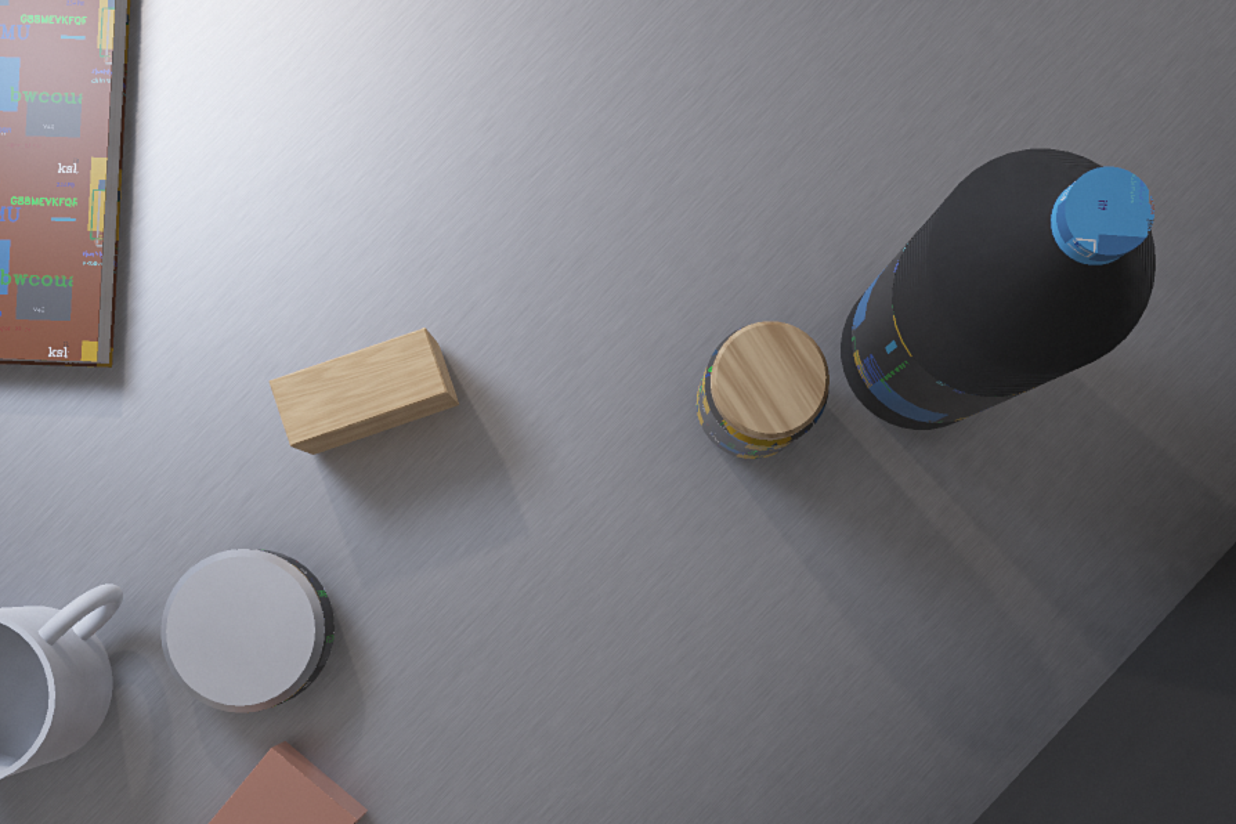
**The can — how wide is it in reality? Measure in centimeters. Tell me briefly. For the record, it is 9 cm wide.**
Based on your figure, 9 centimeters.

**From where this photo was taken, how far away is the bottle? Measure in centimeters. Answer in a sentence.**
The depth is 54.8 centimeters.

